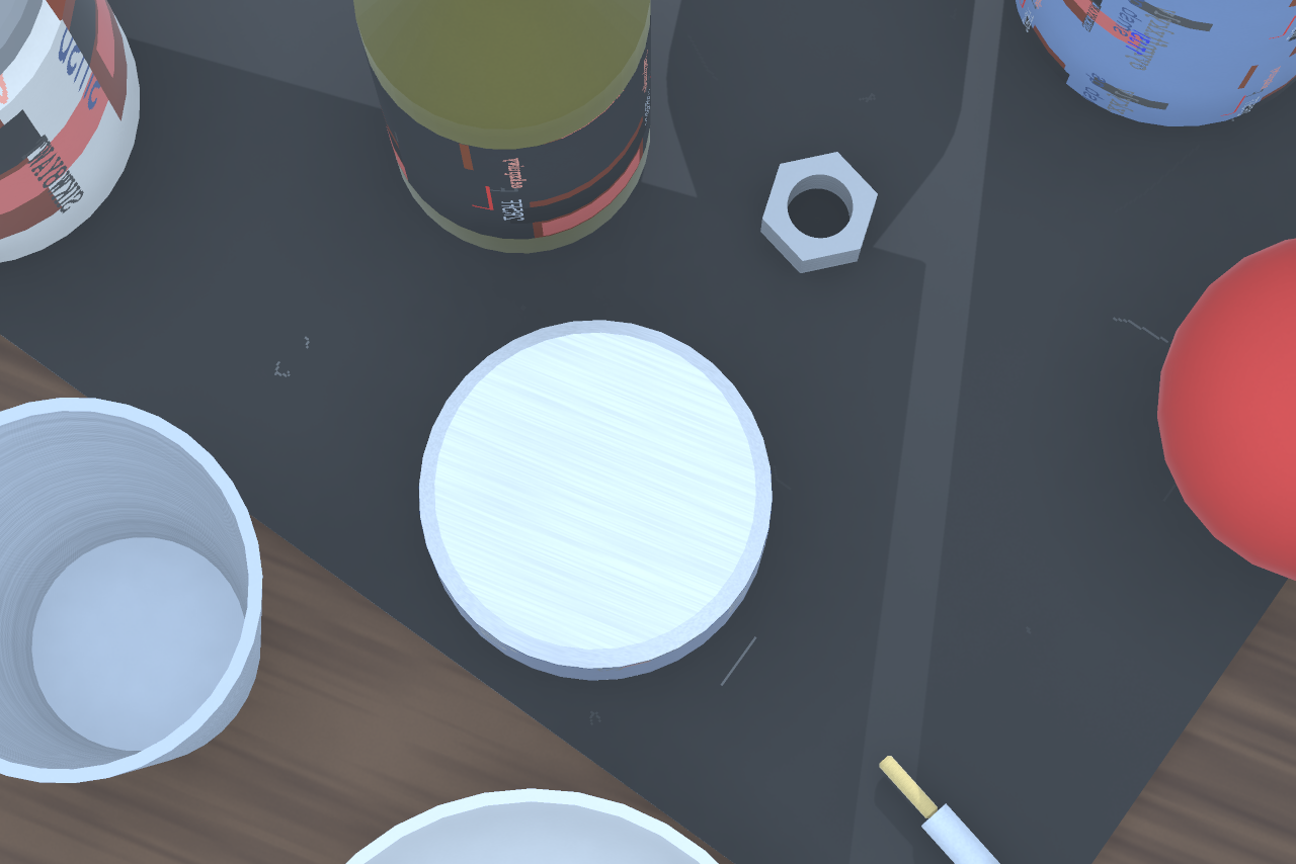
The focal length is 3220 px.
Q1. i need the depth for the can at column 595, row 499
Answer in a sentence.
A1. The camera is separated from the can at column 595, row 499 by 77.1 cm.

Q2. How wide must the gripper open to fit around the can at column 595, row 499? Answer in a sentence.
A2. The width across the can at column 595, row 499 works out to 8.4 cm.

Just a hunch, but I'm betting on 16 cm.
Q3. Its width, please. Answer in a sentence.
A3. The can at column 595, row 499 measures 8.4 cm across.

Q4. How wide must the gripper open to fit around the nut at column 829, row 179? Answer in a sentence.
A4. The nut at column 829, row 179 has a width of 2.5 cm.

